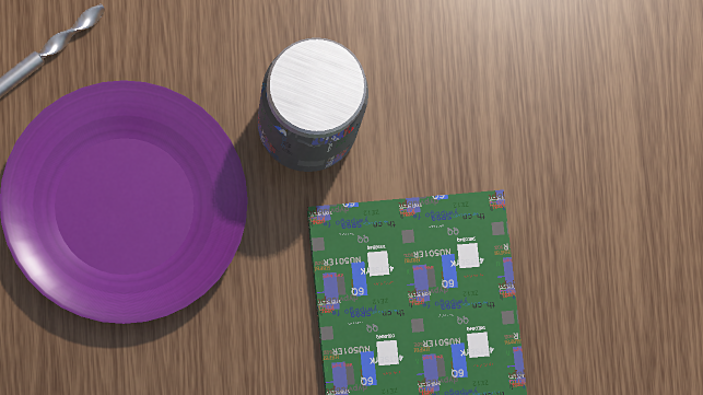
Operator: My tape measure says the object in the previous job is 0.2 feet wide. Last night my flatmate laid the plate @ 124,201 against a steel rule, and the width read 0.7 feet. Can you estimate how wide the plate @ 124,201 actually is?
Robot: 0.7 feet
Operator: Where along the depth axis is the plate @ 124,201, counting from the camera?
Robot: 5.9 feet
